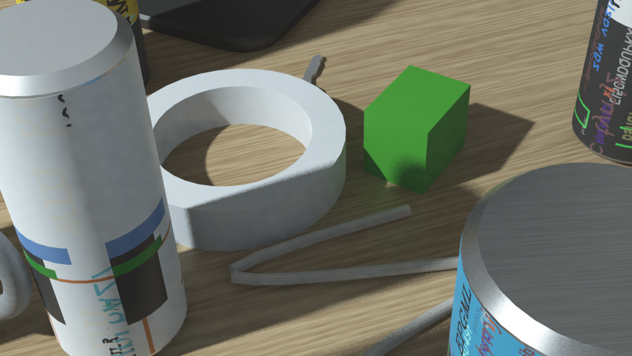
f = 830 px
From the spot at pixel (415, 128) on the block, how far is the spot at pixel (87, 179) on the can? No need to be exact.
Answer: The 3D distance between the spot at pixel (415, 128) on the block and the spot at pixel (87, 179) on the can comes to 0.16m.
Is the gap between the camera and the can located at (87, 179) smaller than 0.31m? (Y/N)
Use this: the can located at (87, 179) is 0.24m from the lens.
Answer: Y
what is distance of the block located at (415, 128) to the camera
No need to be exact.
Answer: Seen from the camera, the block located at (415, 128) lies at a depth of 0.35m.
